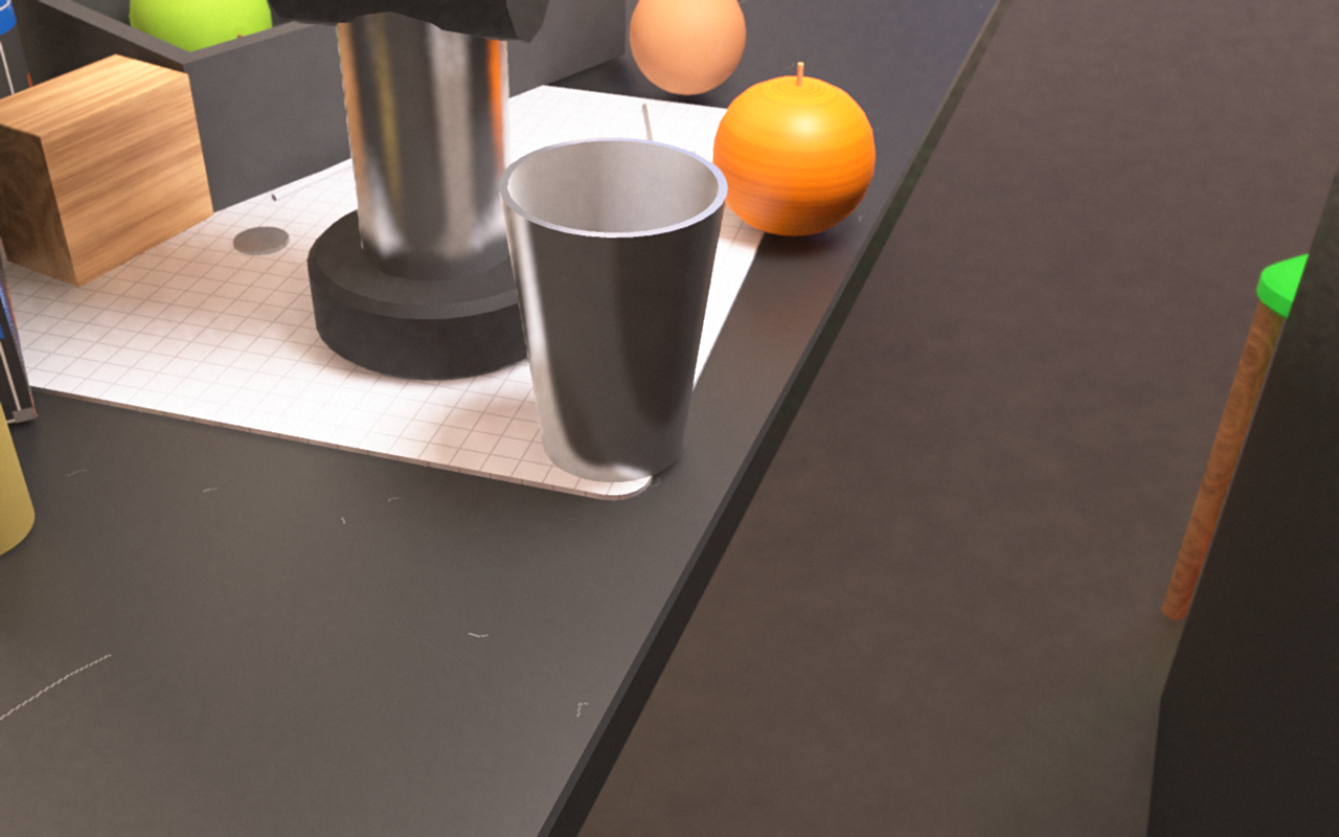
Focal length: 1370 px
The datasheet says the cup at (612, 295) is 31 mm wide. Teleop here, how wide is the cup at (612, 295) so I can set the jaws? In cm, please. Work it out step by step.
Physical size ~ 3.1 cm (your figure)
Answer: 3.1 cm
